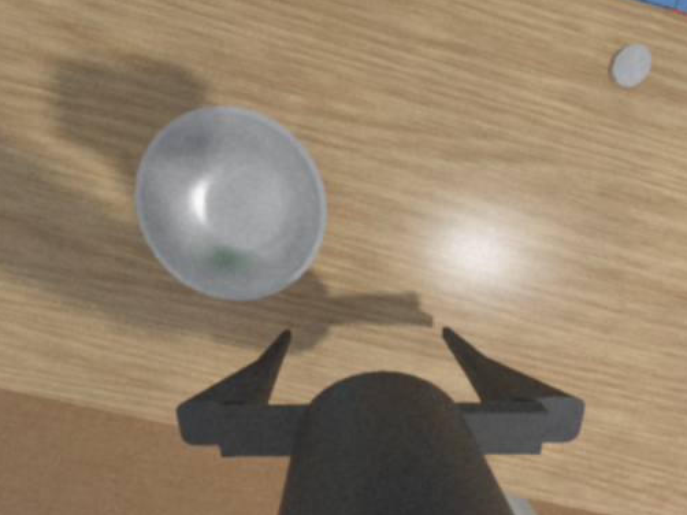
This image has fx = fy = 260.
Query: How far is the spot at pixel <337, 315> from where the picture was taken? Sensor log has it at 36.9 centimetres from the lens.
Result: 36.9 centimetres.
